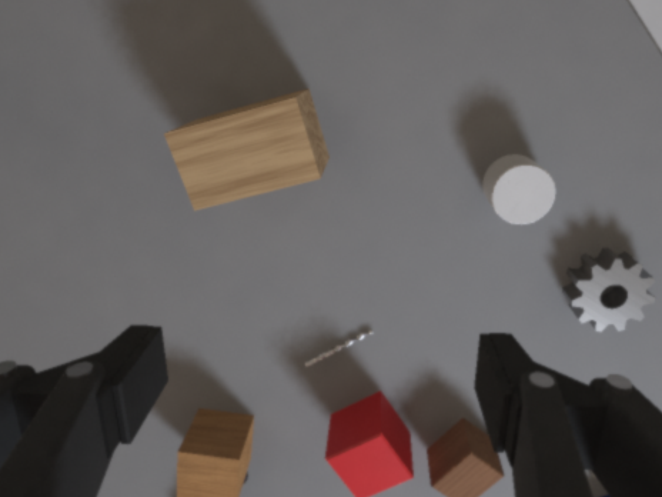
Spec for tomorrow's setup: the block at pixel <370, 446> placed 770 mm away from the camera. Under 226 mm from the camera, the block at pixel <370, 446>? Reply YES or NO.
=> NO
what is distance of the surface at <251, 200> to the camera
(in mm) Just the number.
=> 285
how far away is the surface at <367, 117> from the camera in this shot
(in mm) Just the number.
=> 260
